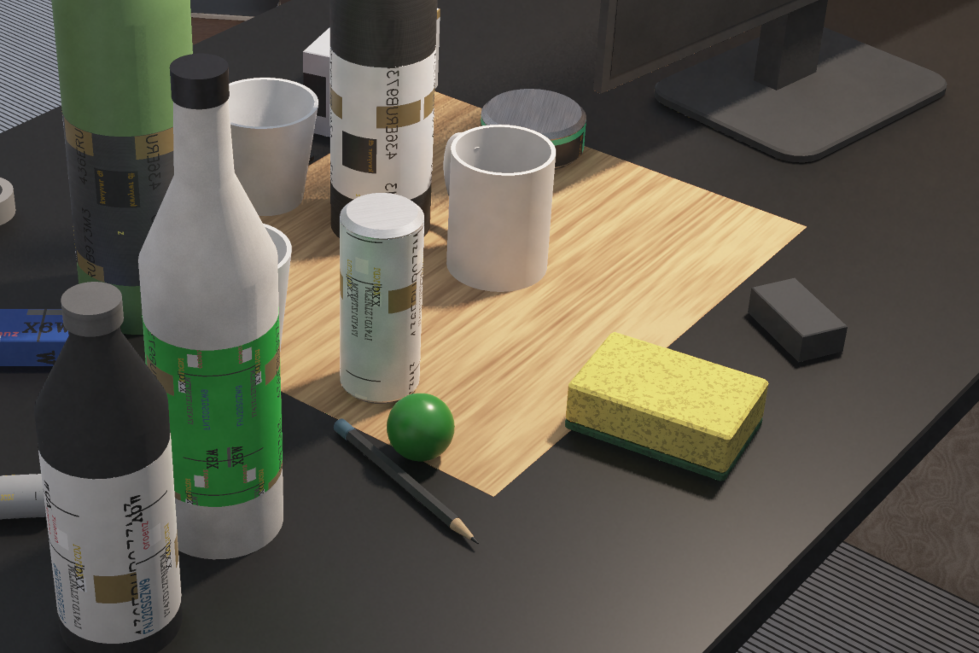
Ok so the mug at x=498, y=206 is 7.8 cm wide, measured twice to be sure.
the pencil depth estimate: 121.3 cm.
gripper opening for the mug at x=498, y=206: 7.8 cm.
